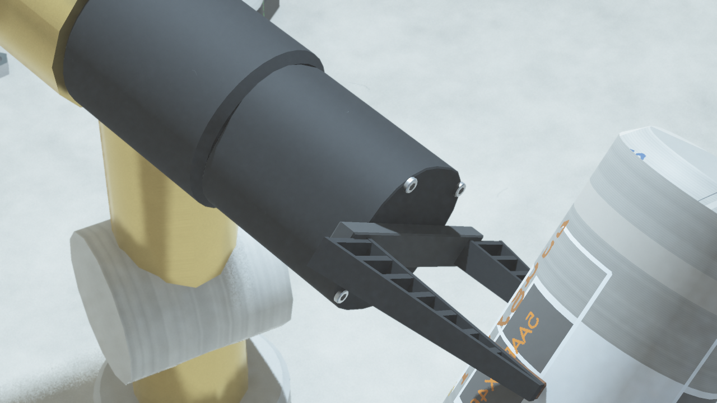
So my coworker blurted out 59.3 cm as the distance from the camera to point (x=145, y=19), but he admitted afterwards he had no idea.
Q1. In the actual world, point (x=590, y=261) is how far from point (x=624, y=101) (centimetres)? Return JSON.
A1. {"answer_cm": 72}

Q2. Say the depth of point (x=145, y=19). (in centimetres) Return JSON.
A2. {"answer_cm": 50.1}

